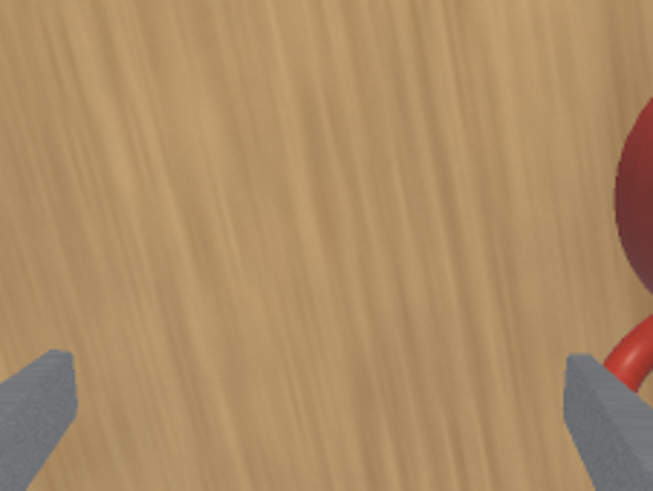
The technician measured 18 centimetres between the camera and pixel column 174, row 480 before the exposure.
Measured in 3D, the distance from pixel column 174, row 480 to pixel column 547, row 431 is 8.2 centimetres.
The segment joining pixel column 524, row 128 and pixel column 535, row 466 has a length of 7.4 centimetres.
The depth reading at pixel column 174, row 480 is 18 centimetres.
